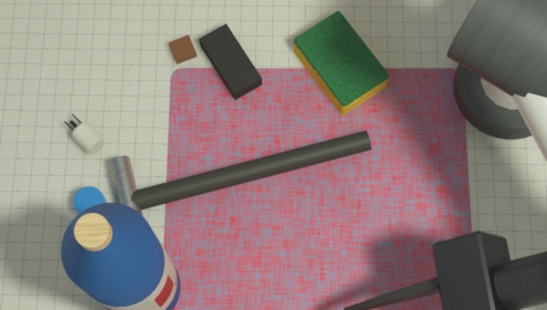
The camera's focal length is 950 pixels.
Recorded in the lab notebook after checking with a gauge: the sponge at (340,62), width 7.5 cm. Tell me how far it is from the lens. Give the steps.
Actual size ~ 7.5 cm, as given
Edge pixels: (315, 81), (365, 44)
Apparent size = sqrt((365 - 315)**2 + (81 - 44)**2) = 62 px
Distance = focal length * actual size / apparent size = 950 * 7.5 / 62 = 114.9 cm
